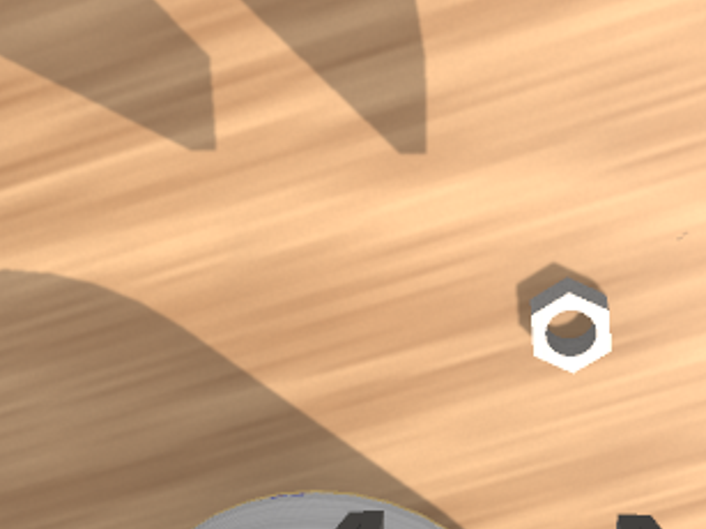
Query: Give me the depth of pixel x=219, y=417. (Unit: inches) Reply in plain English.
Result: Roughly 9.1 inches.
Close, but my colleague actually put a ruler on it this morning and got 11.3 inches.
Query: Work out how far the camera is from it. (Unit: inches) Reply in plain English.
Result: No need to estimate: it's 11.3 inches.
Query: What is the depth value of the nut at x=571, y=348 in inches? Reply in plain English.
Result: That's 10.5 inches.
